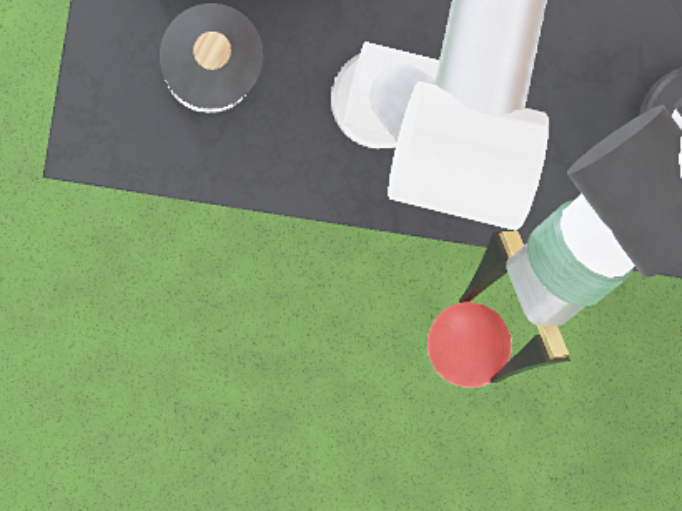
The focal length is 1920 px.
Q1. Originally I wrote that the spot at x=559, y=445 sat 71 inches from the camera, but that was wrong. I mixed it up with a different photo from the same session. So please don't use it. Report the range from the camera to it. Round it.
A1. I'd estimate 102 inches.

